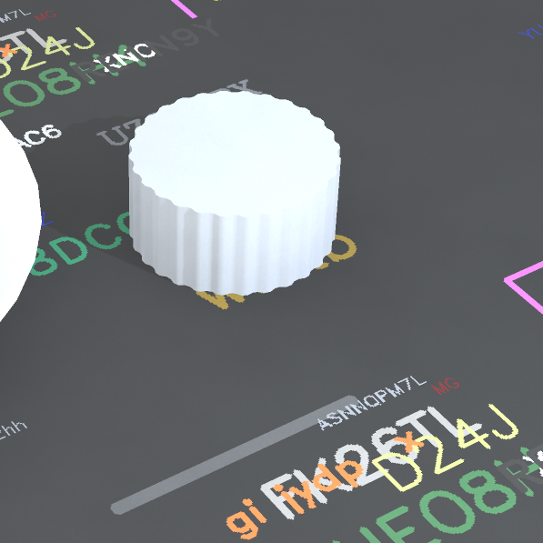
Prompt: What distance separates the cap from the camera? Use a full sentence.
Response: Relative to the camera, the cap sits at a depth of 518 millimeters.

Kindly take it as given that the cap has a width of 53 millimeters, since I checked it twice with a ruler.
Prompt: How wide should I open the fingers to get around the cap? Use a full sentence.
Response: The physical width of the cap comes out to 53 millimeters.

